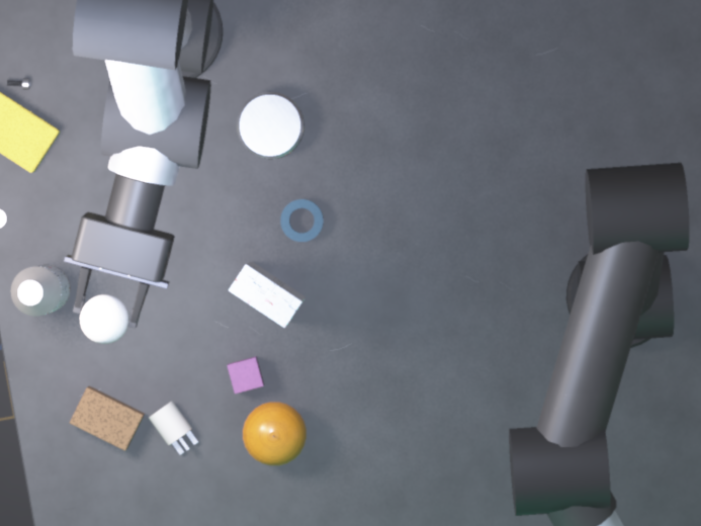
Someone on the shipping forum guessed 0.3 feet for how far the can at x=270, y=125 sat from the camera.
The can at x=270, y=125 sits 13 feet from the camera.
